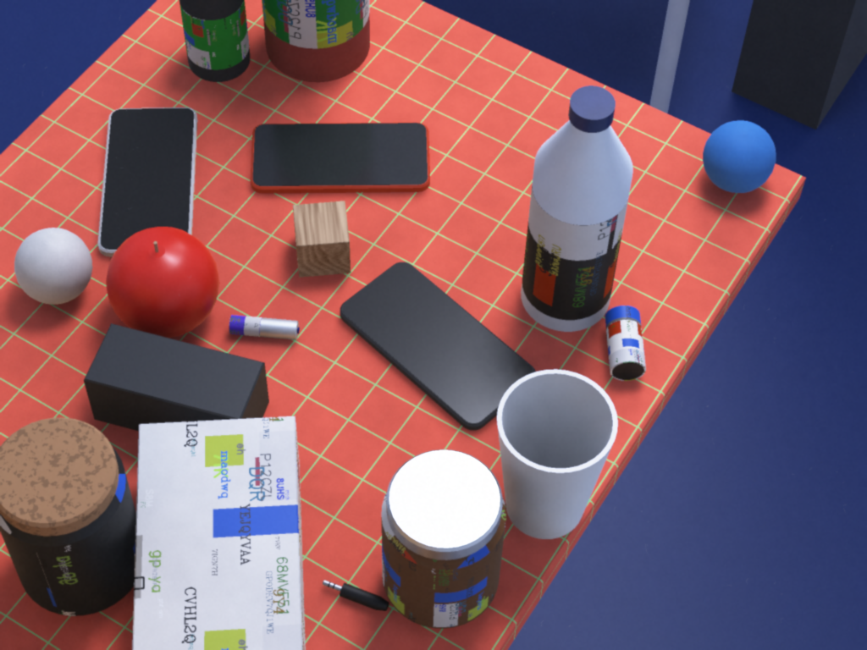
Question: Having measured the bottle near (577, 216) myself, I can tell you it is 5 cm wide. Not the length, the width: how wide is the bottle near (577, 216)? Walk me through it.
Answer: Physical size ≈ 5.0 cm (your figure)
So the width is 5.0 cm.
